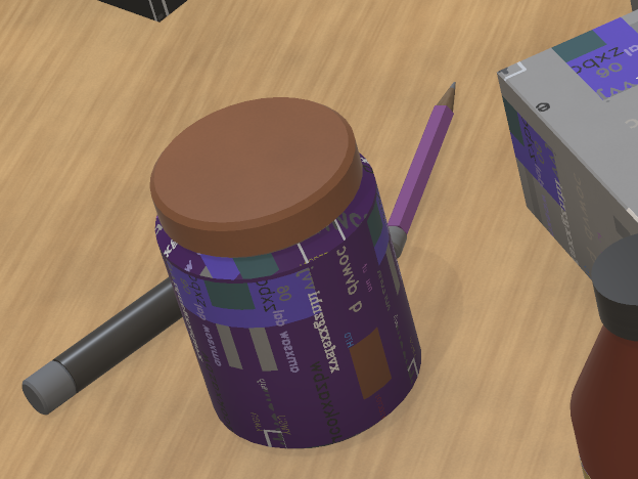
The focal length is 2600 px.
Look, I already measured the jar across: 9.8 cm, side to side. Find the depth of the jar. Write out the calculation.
Real span ≈ 9.8 cm, as given
Opposite edges: (180, 308), (391, 238)
Span in pixels = √((391 - 180)² + (308 - 238)²) = 222 px
Depth = focal length × real span / span in pixels = 2600 × 9.8 / 222 = 114.8 cm
